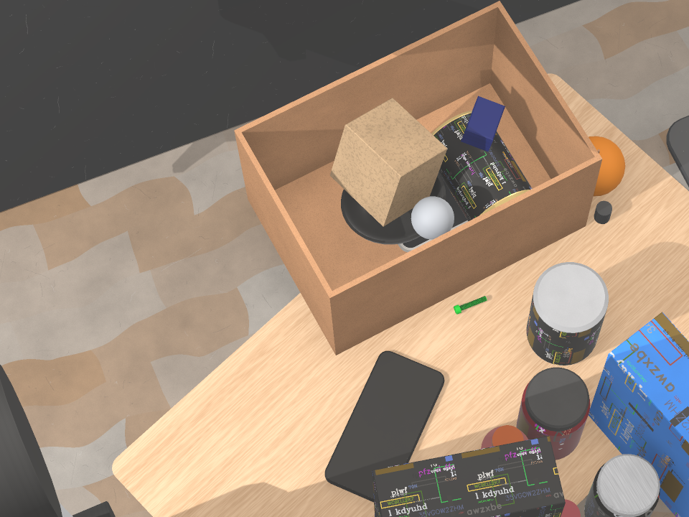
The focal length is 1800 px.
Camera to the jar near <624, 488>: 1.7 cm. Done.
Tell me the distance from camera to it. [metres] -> It looks closer to 1.68 m, so I'd double-check that 1.7 cm.
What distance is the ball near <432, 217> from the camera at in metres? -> I'd say 1.76 m.
